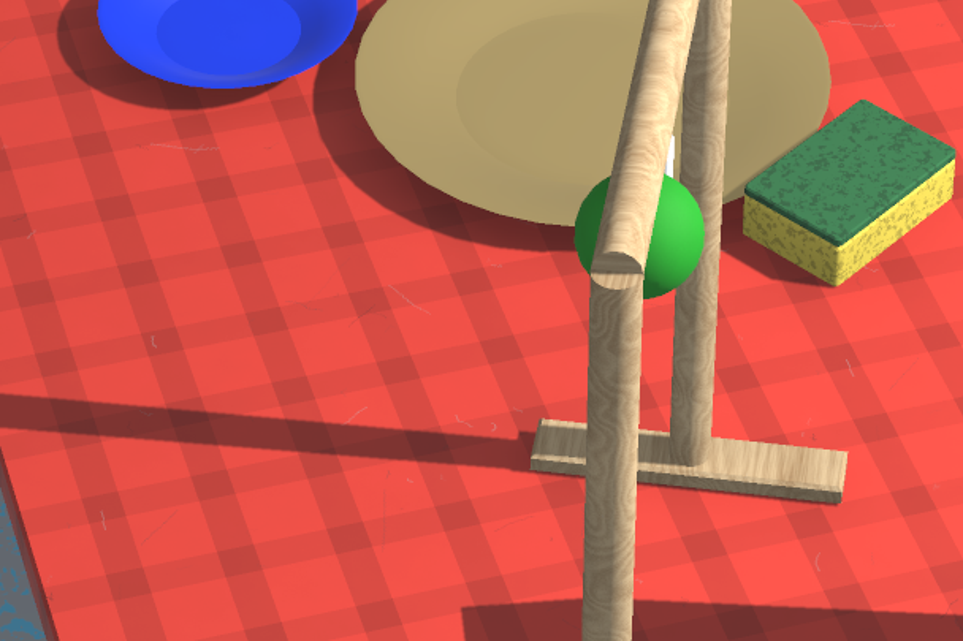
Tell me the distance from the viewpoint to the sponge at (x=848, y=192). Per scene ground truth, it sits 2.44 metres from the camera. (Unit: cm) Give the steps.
Distance from the camera ≈ 244.0 cm (your figure)
No estimate is needed, so the answer is 244.0 cm.
